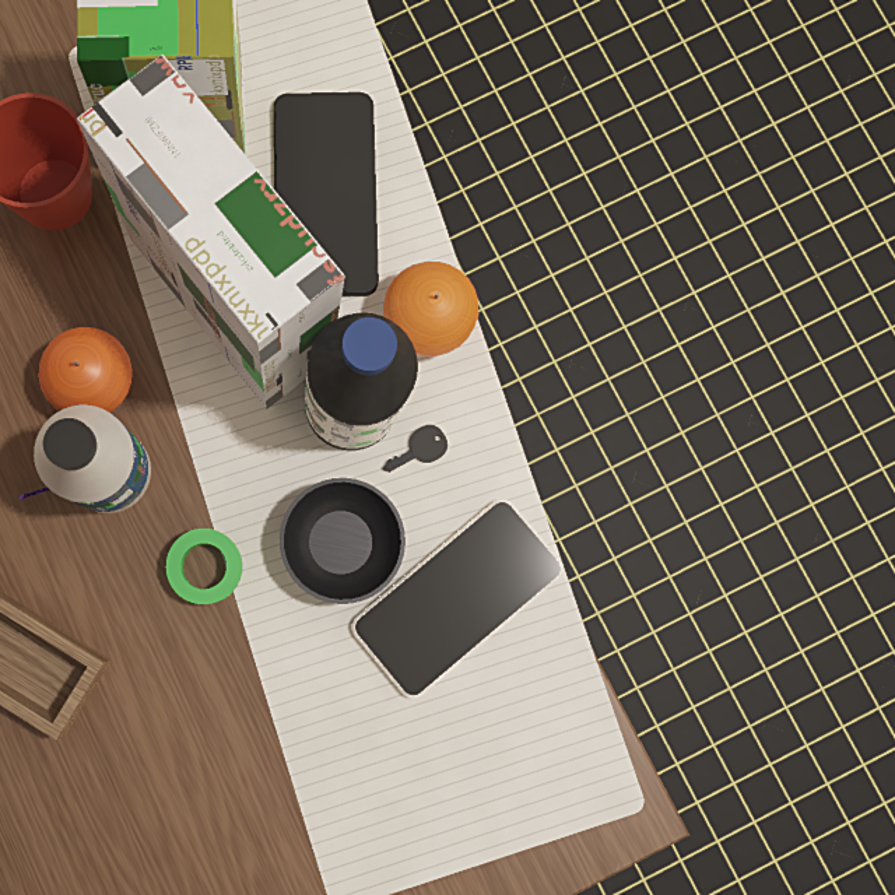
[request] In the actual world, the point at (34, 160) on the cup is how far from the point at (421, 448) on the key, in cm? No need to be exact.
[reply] 35 centimetres
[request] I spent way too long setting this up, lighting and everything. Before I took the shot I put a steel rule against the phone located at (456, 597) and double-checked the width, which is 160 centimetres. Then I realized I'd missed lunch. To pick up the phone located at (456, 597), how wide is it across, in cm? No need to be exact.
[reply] Roughly 7 centimetres. The 160 centimetres figure must have the wrong number or unit.
